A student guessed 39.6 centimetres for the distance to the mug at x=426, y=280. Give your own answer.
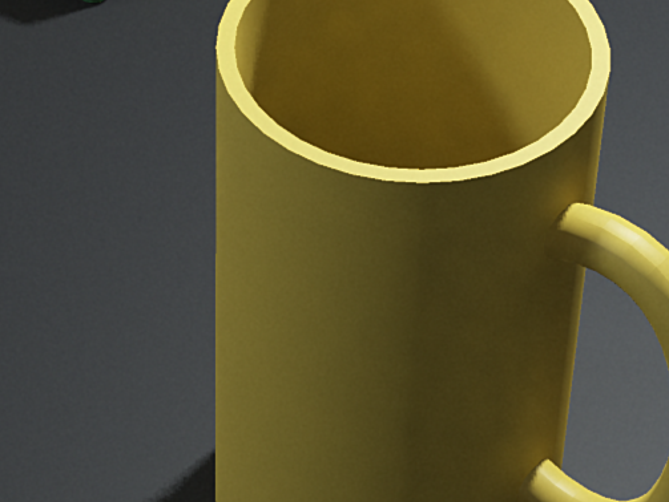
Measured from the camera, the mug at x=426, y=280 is 50.4 centimetres away.
